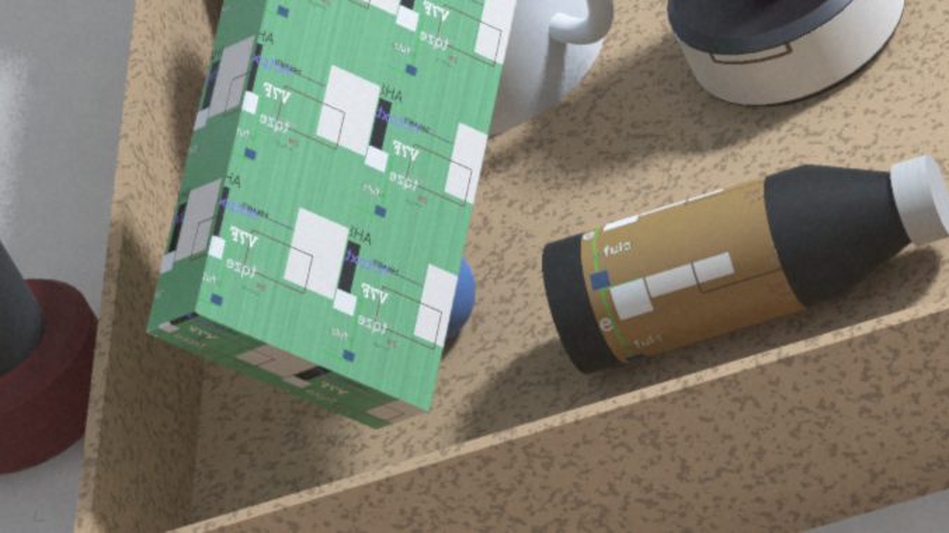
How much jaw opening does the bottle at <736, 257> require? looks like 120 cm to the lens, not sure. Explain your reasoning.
Distance from the camera ≈ 205.2 cm
Edges: (729, 186), (769, 319)
Size in the image = √((769 − 729)² + (319 − 186)²) = 139 px
Focal length ≈ 5850 px
Real size = distance from the camera × size in the image / focal length = 205.2 × 139 / 5850 = 4.9 cm
